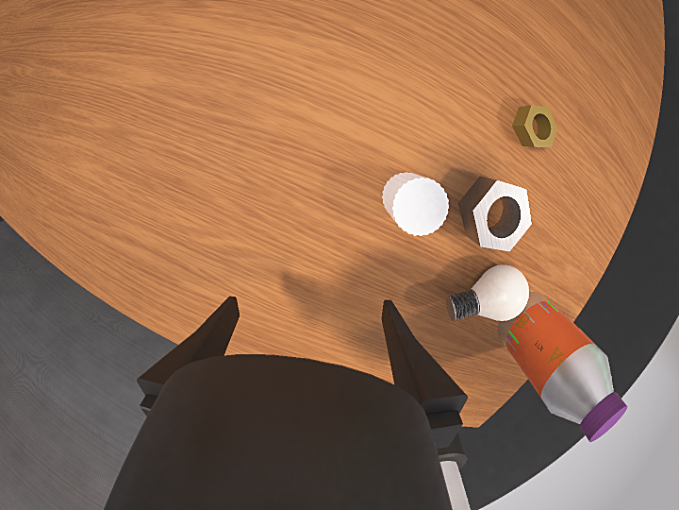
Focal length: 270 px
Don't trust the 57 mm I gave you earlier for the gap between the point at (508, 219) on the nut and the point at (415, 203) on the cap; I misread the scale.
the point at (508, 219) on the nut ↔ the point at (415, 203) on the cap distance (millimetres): 74
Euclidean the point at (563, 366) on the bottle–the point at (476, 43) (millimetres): 198
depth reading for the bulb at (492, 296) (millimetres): 143
